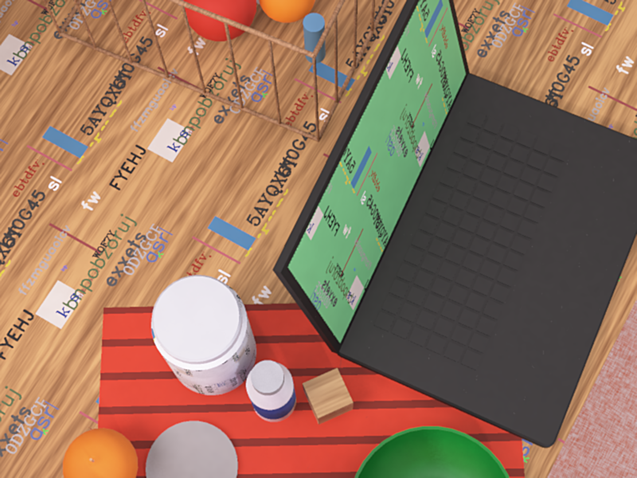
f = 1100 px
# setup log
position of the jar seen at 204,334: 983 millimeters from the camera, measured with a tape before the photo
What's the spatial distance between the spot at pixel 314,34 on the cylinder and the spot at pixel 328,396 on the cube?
383 millimeters.
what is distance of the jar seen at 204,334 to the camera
983 millimeters.
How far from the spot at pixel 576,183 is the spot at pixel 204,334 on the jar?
439 millimeters.
